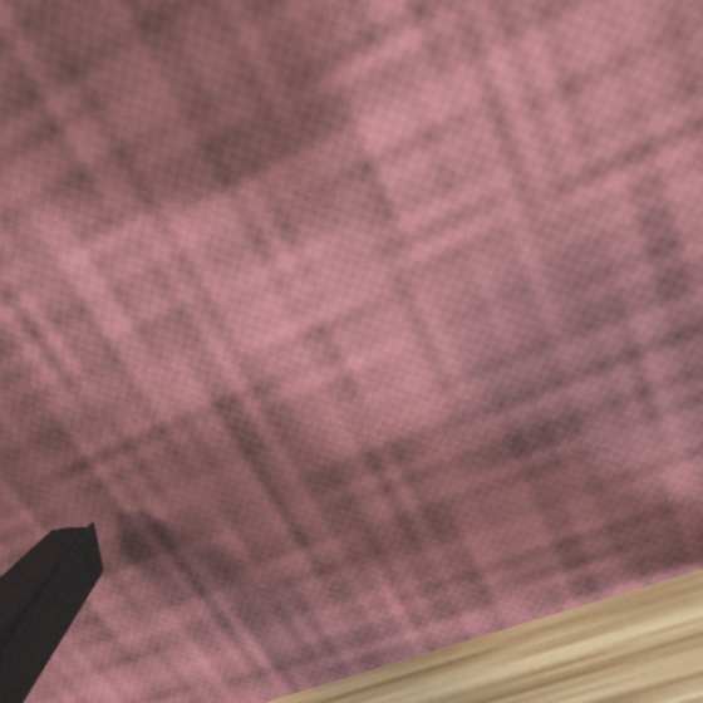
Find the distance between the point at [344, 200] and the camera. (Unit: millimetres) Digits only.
69

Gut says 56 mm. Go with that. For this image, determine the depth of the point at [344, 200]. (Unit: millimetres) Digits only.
69

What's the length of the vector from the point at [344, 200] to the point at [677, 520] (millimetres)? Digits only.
74

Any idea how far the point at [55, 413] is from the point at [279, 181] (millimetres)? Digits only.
52

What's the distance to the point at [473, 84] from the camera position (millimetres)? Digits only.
64

